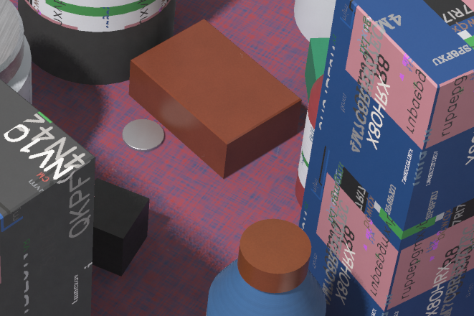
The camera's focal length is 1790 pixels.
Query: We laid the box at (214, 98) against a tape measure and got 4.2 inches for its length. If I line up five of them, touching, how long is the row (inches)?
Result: It works out to 21 inches.
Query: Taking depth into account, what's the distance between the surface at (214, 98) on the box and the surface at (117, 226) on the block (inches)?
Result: Straight line: 5.2 inches.
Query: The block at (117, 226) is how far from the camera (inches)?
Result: 44.2 inches.
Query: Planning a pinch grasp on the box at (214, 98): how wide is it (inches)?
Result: 2.9 inches
